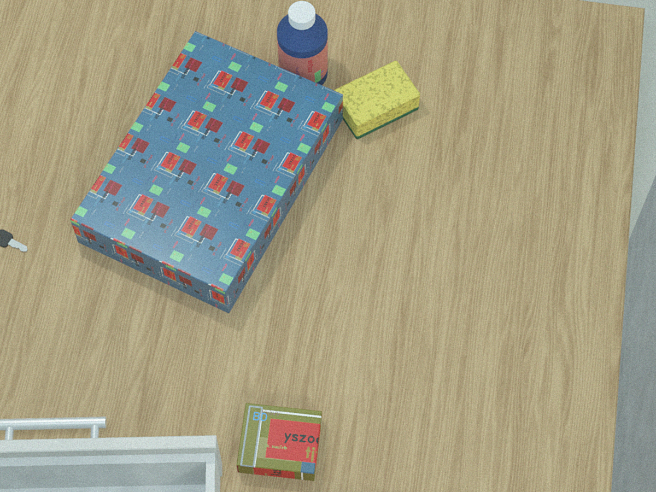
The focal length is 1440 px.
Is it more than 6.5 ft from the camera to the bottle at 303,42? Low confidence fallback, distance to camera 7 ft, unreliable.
no
